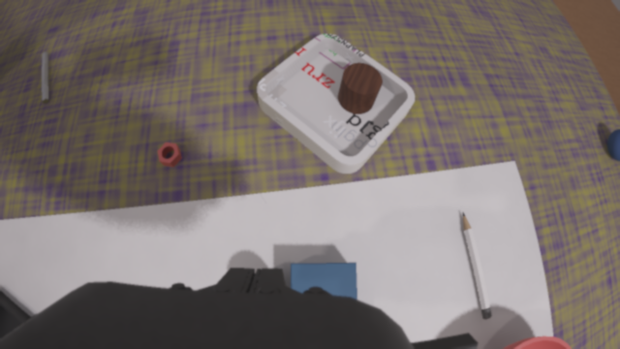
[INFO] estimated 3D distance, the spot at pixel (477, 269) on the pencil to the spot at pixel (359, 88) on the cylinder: 16 cm
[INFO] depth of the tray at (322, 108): 25 cm
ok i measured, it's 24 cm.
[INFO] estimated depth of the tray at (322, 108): 24 cm
